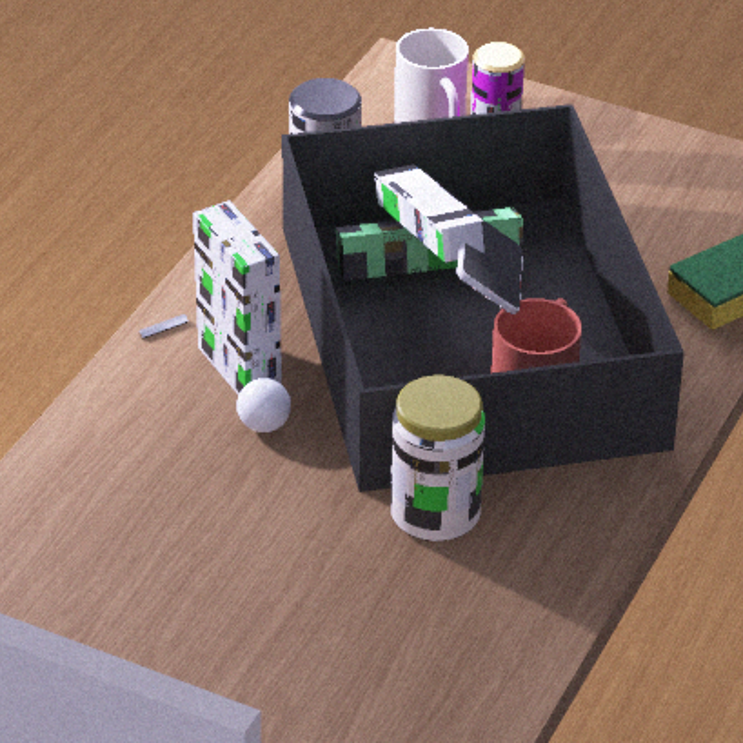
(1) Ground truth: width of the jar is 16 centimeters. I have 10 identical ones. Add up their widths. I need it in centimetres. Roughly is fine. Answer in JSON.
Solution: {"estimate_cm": 160}
